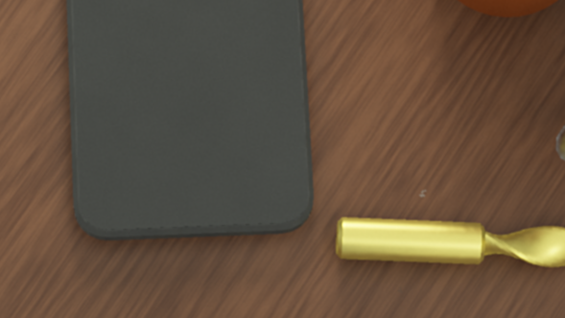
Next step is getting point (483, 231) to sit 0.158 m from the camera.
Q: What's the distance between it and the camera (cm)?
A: 88.8
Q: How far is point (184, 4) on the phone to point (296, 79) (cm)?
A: 4.4
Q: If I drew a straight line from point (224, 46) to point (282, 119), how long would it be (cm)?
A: 3
